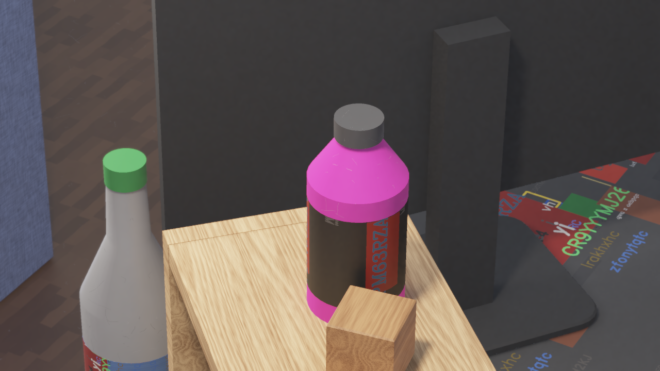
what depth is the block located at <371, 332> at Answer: 4.1 ft
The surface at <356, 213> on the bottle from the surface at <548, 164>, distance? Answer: 1.8 ft
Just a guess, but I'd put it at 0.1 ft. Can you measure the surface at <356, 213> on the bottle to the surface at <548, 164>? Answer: 1.8 ft
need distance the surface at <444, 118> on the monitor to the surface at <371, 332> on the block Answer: 1.5 ft
